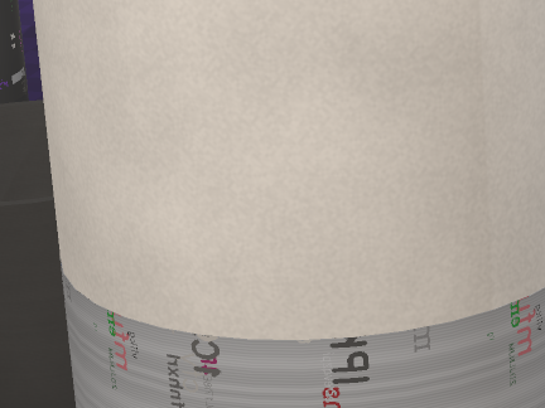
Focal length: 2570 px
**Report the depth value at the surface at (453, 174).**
Roughly 14.8 inches

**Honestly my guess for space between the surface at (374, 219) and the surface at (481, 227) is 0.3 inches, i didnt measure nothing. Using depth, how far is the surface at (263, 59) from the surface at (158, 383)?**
Roughly 2.3 inches

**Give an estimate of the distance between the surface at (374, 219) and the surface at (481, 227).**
Roughly 0.7 inches

